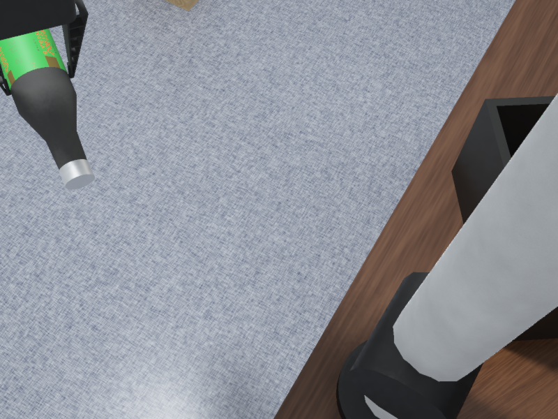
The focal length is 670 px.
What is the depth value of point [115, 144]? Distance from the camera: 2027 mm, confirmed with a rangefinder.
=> 2027 mm.
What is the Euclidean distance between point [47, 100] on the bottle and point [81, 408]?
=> 1152 mm.
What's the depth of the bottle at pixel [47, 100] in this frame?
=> 698 mm.
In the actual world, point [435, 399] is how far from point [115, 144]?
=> 1580 mm.
